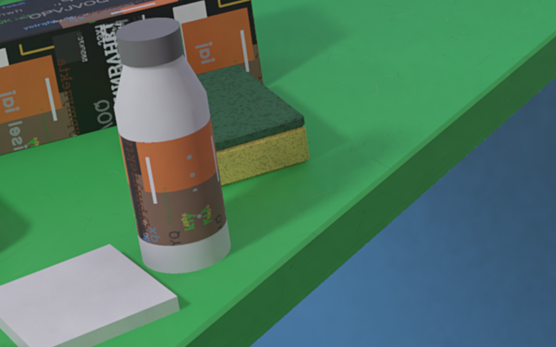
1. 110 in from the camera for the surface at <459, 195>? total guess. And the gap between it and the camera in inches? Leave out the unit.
72
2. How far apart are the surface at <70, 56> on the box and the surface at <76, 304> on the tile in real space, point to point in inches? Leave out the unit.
9
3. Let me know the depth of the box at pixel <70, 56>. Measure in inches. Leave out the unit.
35
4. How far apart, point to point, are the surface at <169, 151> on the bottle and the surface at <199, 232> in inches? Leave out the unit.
2
